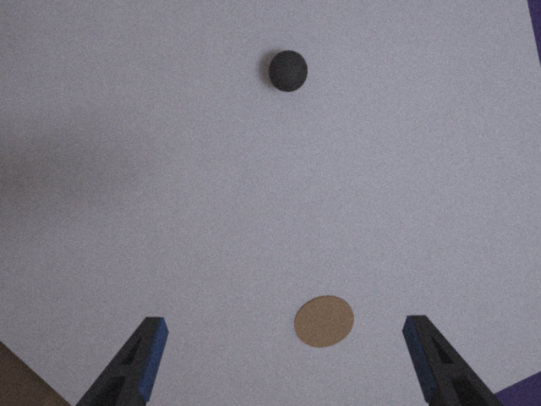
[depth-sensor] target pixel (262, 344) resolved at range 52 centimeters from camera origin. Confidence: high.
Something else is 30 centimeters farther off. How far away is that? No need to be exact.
82 centimeters.
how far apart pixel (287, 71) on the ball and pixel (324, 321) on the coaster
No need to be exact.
36 centimeters.
